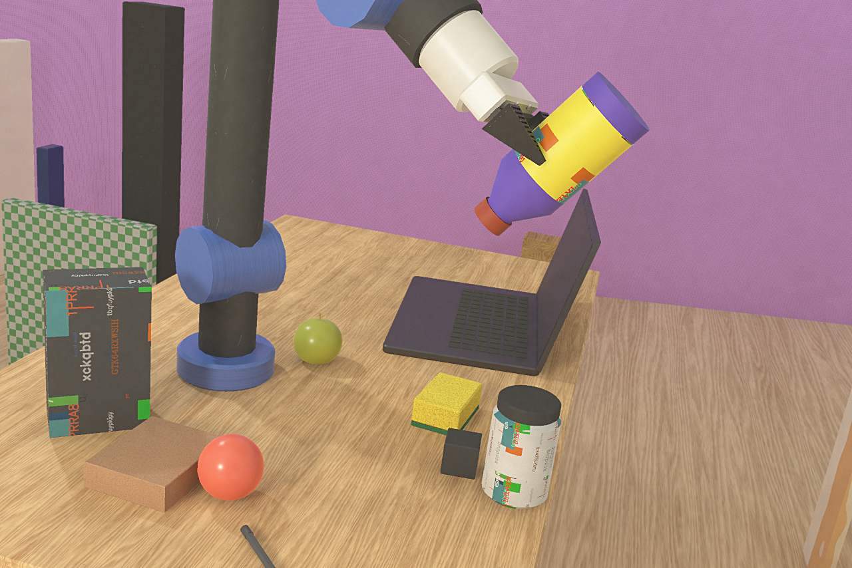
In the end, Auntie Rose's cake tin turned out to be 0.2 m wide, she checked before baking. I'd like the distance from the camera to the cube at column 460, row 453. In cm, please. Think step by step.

Actual span ~ 3.6 cm
Endpoints: (443, 450), (477, 456)
Apparent span = sqrt((477 - 443)**2 + (456 - 450)**2) = 35 px
Focal length ~ 870 px
Depth = focal length * actual span / apparent span = 870 * 3.6 / 35 = 89.5 cm
